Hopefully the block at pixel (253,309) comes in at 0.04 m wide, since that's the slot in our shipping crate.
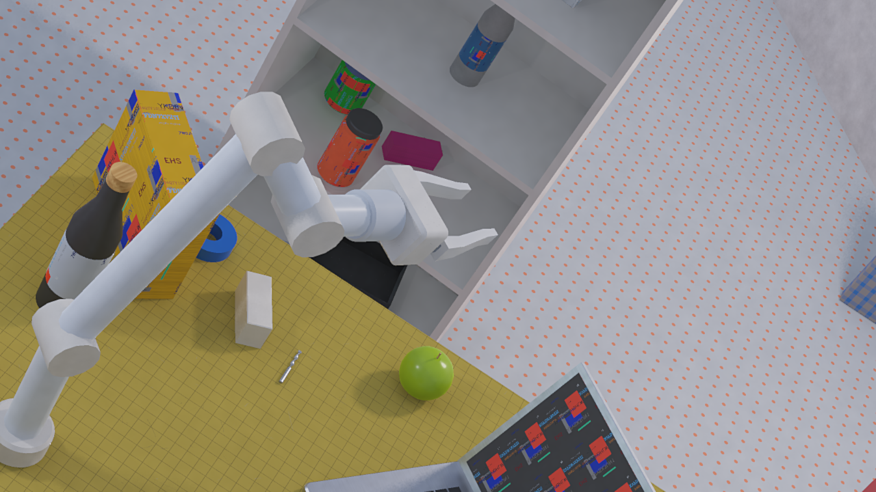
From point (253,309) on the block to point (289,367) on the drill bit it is 0.08 m.
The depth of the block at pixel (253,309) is 2.32 m.
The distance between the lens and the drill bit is 2.33 m.
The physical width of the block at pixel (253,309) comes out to 0.05 m.
